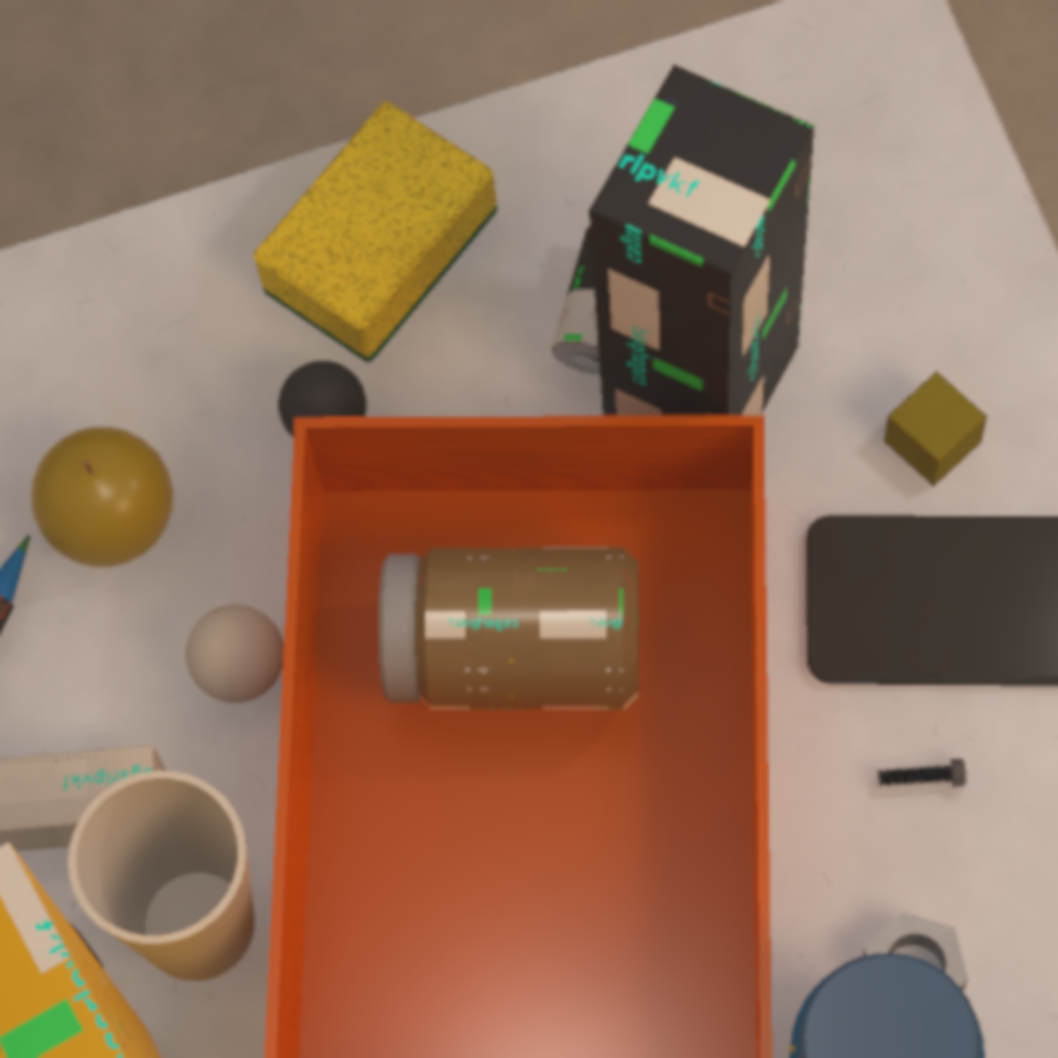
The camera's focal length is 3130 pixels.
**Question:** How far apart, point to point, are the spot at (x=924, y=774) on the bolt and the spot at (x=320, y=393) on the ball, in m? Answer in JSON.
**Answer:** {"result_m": 0.31}

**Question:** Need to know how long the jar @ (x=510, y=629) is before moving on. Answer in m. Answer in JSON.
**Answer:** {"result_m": 0.11}

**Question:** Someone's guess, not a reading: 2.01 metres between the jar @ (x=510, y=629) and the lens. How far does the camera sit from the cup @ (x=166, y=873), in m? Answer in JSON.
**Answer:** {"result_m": 1.33}

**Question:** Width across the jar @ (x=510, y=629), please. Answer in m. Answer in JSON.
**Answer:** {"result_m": 0.07}

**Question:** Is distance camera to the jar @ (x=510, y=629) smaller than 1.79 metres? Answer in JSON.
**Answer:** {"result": true}

